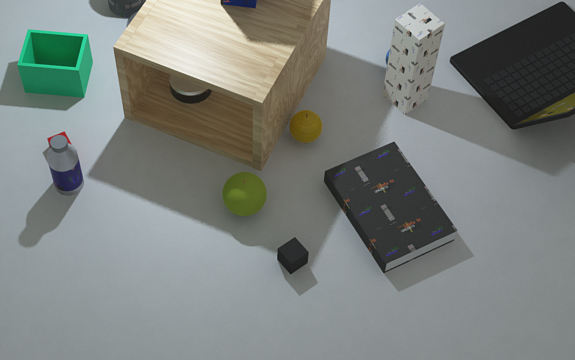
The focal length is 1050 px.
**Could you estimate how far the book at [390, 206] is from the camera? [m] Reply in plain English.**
Roughly 1.93 metres from the viewpoint.

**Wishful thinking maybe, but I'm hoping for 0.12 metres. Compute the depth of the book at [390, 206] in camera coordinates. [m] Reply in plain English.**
Close to 1.93 metres.

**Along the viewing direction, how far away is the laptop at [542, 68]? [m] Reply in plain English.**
2.15 metres, roughly.

